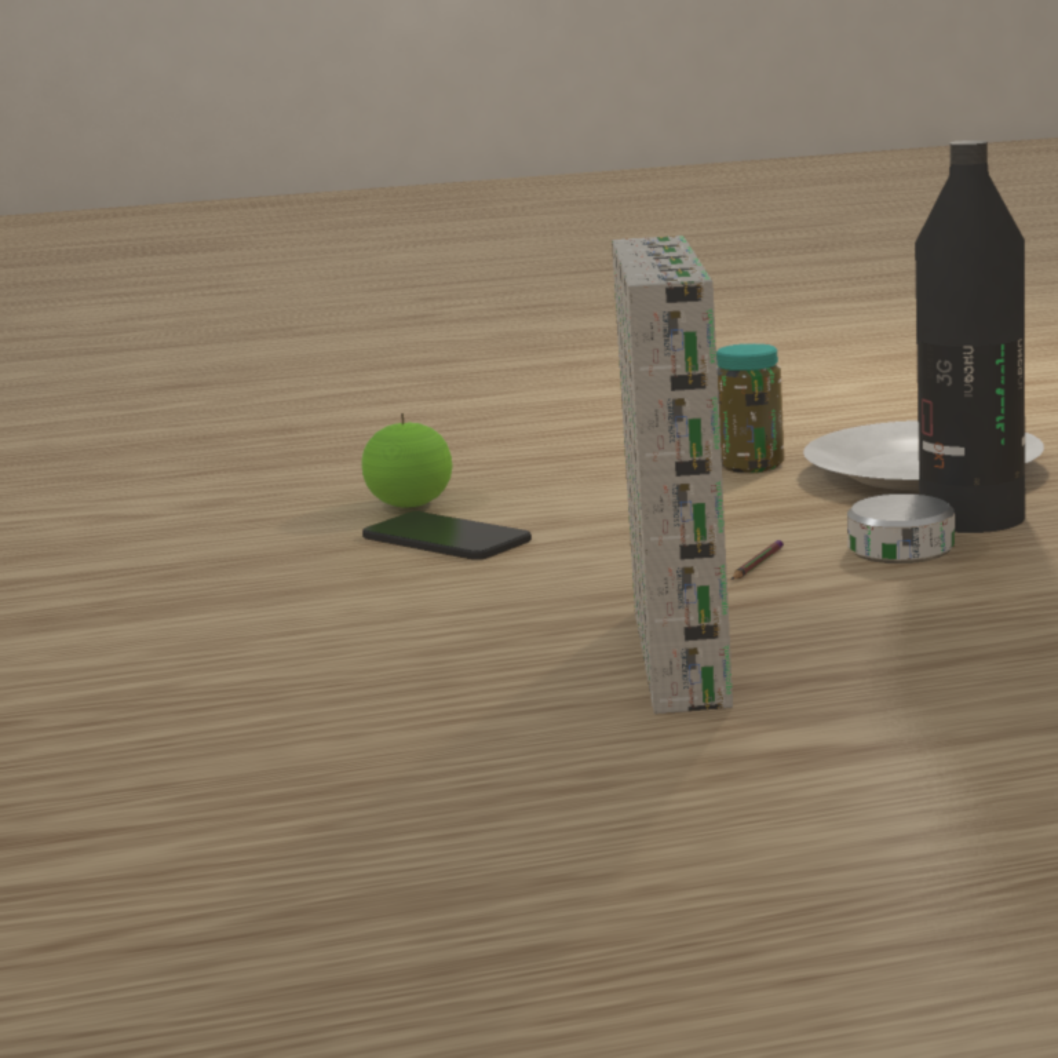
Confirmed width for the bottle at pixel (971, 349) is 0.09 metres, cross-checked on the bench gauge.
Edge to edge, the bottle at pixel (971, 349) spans 0.09 metres.
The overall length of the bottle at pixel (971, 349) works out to 0.33 metres.
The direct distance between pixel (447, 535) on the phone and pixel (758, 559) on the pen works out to 0.29 metres.
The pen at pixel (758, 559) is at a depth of 1.59 metres.
